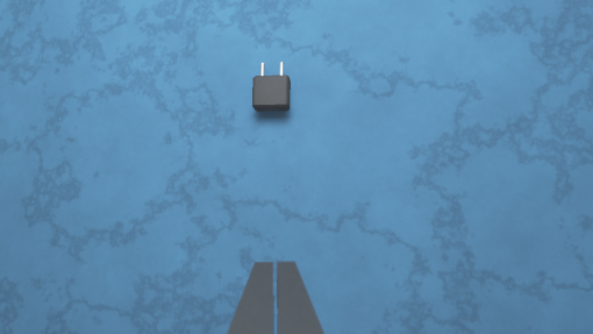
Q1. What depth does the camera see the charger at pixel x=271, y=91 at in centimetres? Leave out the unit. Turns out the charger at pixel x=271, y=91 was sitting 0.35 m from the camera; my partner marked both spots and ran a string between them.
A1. 35

